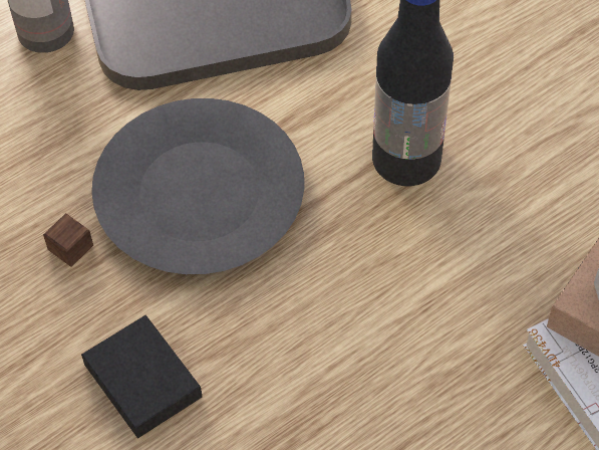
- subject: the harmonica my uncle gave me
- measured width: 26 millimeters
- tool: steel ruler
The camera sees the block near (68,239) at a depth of 1187 millimeters.
